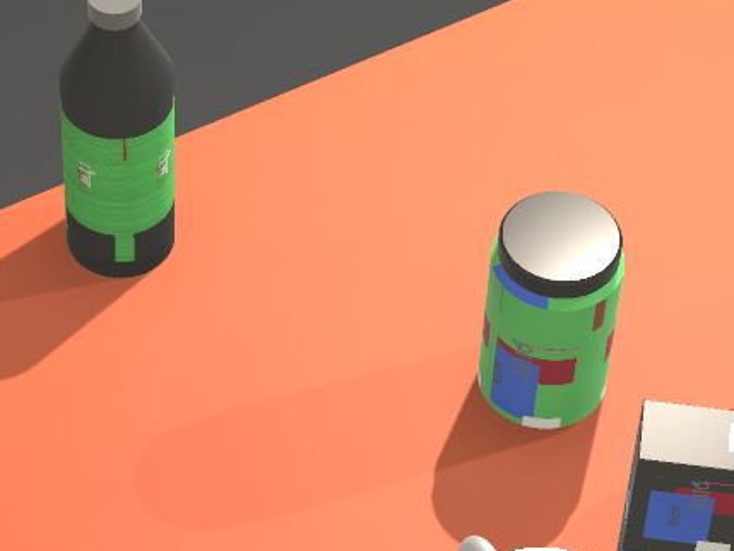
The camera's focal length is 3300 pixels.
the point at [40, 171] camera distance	2.9 m
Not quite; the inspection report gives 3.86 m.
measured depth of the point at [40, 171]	3.86 m
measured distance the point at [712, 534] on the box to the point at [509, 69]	0.62 m
